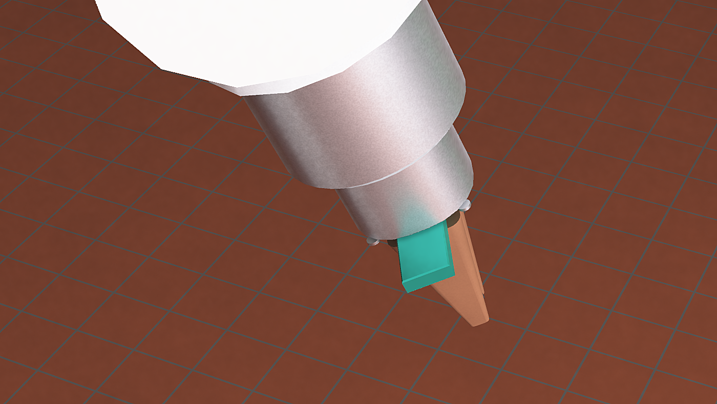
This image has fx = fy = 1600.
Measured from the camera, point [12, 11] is 1552 millimetres away.
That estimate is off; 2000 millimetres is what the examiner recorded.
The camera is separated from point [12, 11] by 2000 millimetres.
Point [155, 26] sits 583 millimetres from the camera.
